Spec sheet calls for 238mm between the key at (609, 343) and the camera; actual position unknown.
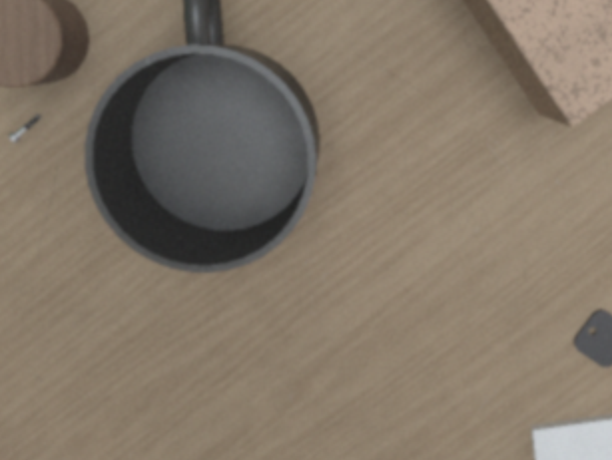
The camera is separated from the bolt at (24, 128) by 454mm.
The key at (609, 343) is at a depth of 465mm.
